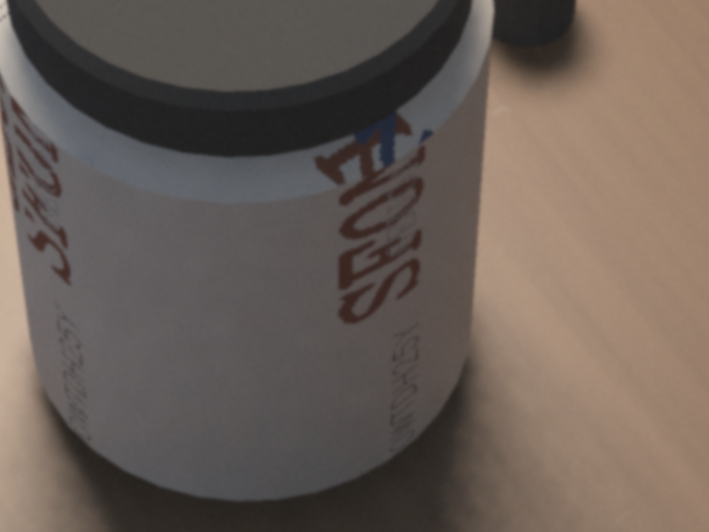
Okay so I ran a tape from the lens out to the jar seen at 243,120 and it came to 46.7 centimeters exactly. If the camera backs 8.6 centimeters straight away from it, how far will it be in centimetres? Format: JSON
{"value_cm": 55.3}

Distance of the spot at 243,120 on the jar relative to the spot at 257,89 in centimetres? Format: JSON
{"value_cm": 0.5}

